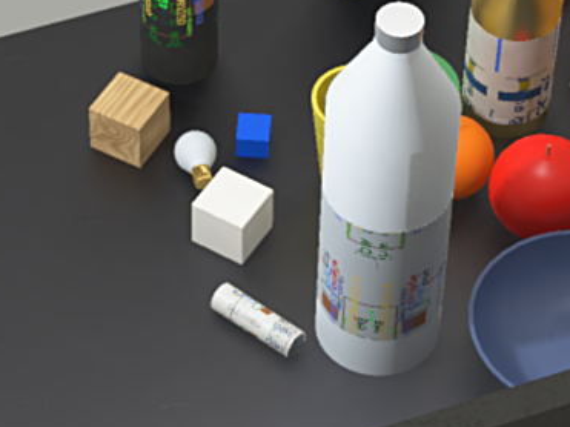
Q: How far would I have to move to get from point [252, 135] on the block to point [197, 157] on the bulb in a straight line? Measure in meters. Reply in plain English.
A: Just about 0.05 m.
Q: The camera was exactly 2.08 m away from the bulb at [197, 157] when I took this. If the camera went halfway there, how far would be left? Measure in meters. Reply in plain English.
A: That comes to 1.04 m.
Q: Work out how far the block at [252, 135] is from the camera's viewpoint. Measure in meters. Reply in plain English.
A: Depth: 2.1 m.
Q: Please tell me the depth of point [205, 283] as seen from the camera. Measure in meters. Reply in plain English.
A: The camera is 2.03 m from point [205, 283].
